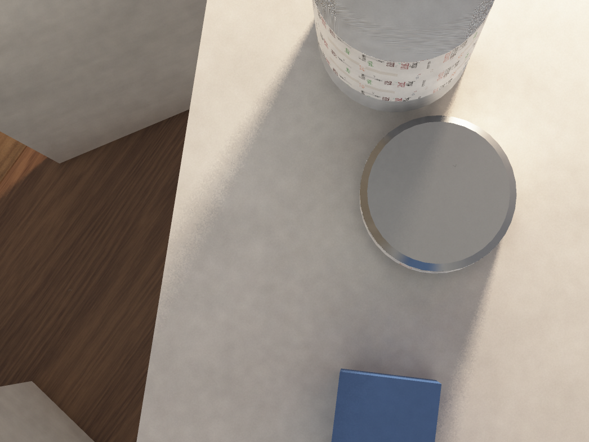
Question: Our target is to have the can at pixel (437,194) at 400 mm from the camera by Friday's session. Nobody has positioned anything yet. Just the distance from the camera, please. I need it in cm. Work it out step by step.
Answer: Physical size: about 8.5 cm
Opposite edges: (381, 250), (492, 138)
Apparent size = sqrt((492 - 381)^2 + (250 - 138)^2) = 158 px
Focal length: about 1440 px
Depth = focal length * physical size / apparent size = 1440 * 8.5 / 158 = 77.5 cm
